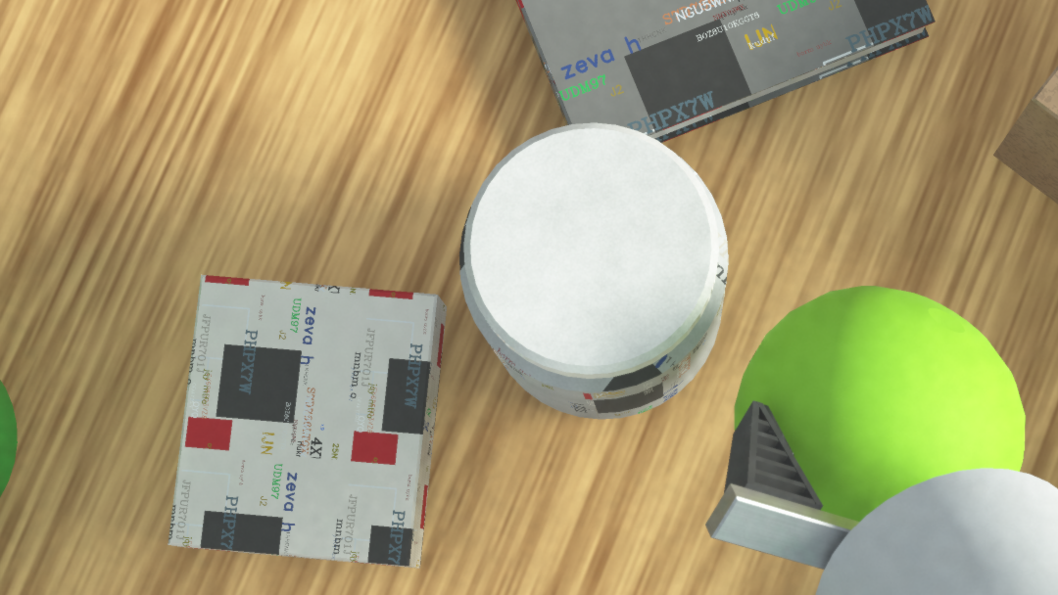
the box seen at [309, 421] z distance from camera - 0.66 metres
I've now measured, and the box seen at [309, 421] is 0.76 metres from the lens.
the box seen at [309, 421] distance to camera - 0.76 metres
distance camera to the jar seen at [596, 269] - 0.673 metres
